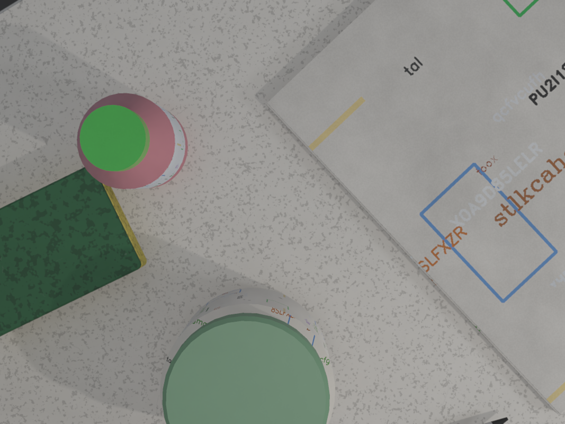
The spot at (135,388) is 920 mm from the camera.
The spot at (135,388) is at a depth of 920 mm.
